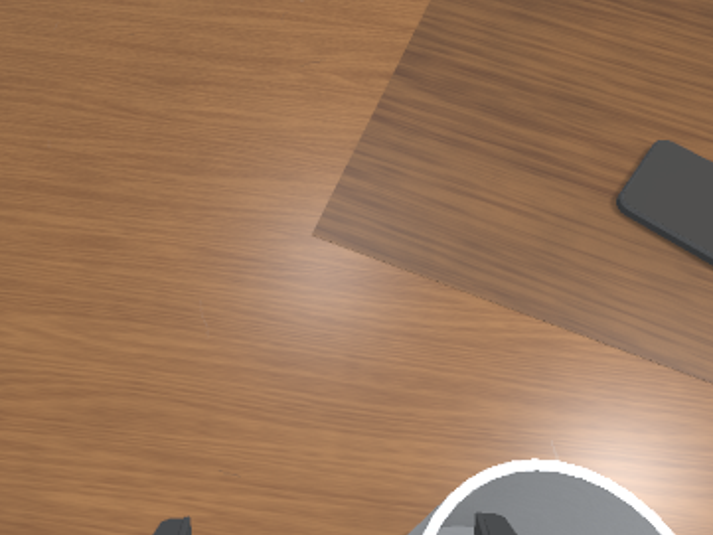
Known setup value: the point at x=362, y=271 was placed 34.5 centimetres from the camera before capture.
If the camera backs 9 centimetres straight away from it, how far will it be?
43.5 centimetres
